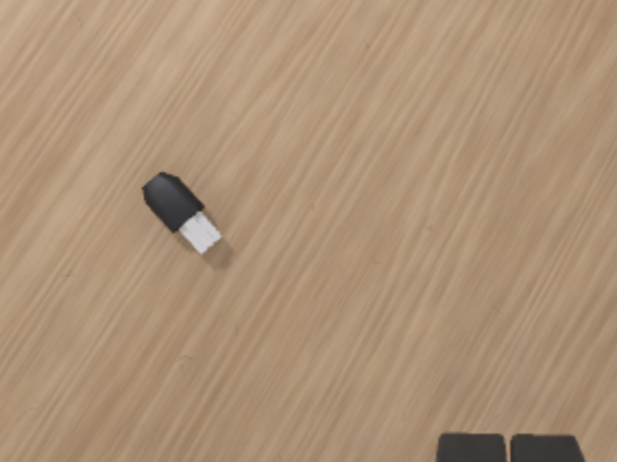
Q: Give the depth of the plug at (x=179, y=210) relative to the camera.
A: That's 362 mm.
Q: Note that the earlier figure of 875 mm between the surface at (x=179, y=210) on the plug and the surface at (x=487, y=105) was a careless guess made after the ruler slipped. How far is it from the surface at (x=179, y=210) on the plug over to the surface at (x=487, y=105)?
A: Roughly 151 mm in a straight line.
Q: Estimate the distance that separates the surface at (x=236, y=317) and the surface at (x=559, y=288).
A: Just about 153 mm.
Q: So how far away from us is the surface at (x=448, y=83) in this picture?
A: Its depth is about 376 mm.
